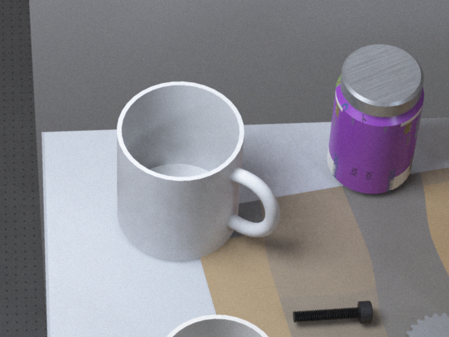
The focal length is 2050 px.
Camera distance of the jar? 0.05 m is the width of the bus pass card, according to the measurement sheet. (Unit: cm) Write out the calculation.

True span ≈ 5.9 cm
Edges: (332, 113), (419, 124)
Span in the image = sqrt((419 - 332)^2 + (124 - 113)^2) = 88 px
Depth = focal length * true span / span in the image = 2050 * 5.9 / 88 = 137.4 cm
